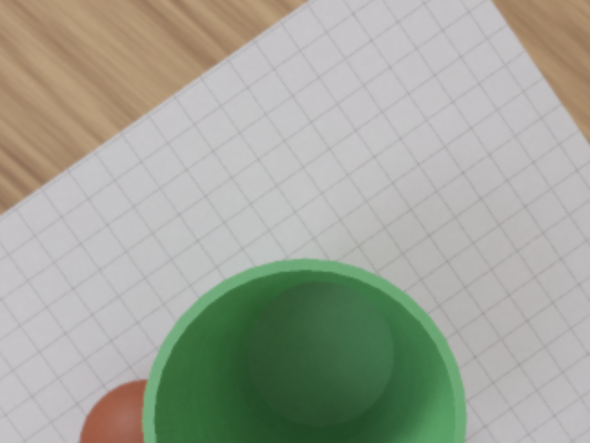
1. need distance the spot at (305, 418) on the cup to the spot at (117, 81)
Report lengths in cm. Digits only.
14
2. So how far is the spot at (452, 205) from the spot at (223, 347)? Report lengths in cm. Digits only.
9.8
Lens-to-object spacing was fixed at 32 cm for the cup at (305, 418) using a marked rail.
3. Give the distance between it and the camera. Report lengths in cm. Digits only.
32
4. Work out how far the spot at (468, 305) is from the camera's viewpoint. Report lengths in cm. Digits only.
31.8
